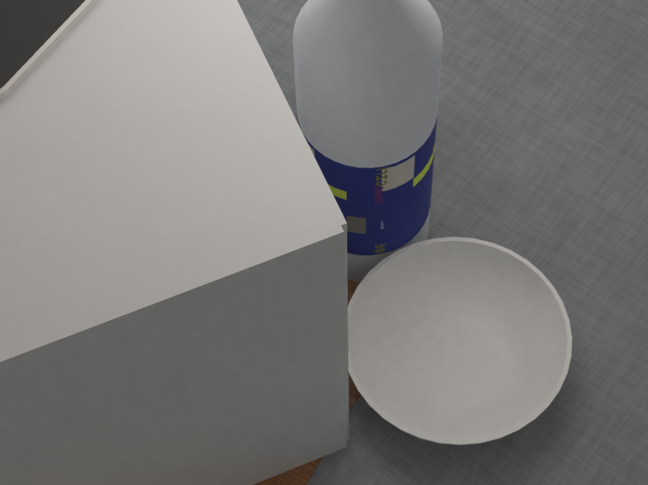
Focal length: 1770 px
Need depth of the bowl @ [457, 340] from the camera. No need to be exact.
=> about 120 cm
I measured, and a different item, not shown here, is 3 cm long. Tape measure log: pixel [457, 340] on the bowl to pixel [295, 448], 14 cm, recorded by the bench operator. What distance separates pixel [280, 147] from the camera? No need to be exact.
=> about 91 cm
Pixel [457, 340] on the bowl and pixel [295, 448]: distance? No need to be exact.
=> 14 cm
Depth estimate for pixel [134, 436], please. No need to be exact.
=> about 100 cm
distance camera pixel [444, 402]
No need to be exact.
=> about 115 cm
